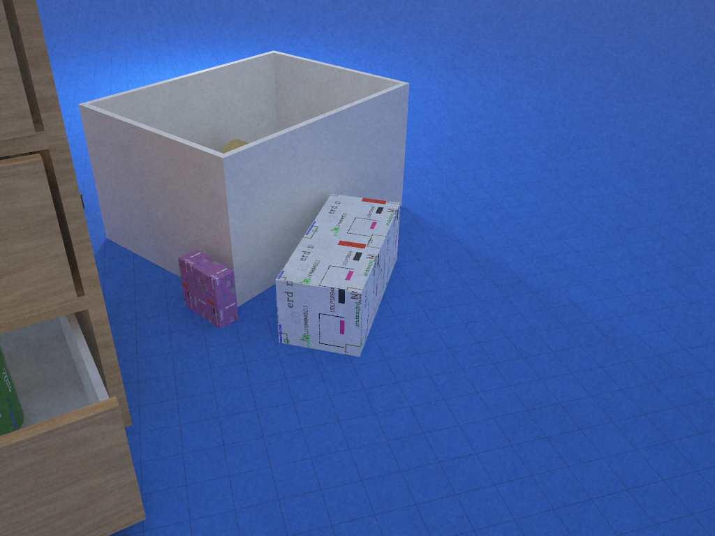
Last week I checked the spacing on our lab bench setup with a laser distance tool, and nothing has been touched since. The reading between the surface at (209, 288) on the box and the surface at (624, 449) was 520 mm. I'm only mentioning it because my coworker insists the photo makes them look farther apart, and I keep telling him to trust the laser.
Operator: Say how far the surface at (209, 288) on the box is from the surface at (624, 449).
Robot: 520 mm
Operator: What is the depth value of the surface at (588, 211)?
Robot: 1167 mm
